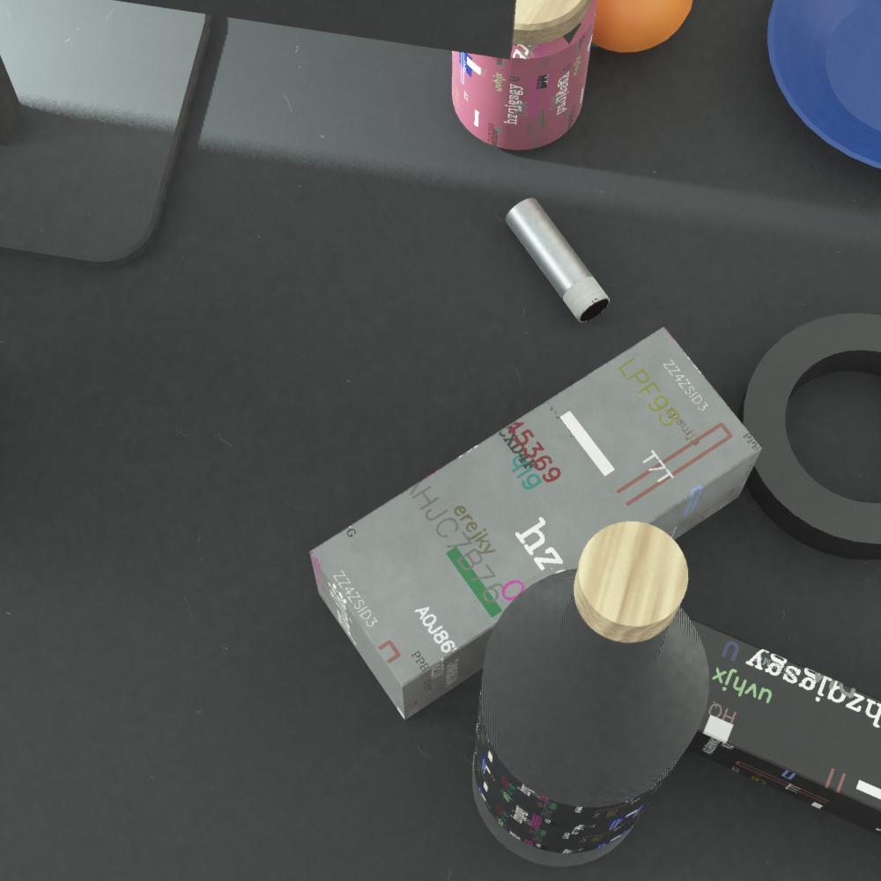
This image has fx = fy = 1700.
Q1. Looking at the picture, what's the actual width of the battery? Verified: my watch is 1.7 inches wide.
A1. My estimate is 0.7 inches.

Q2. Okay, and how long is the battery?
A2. Around 2.7 inches long.

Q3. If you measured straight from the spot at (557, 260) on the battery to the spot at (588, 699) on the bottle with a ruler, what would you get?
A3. My estimate is 13.3 inches.

